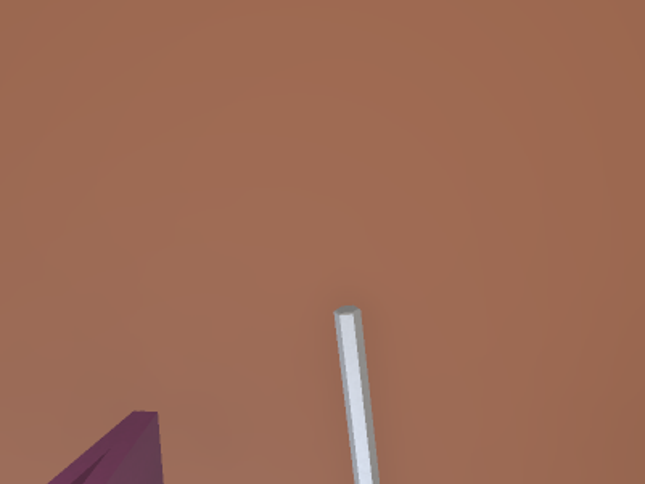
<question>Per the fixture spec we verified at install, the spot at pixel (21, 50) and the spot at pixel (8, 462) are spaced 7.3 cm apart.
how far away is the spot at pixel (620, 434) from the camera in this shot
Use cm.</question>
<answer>around 10.7 cm</answer>
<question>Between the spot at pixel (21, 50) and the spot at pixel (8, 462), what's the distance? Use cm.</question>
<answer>7.3 cm</answer>
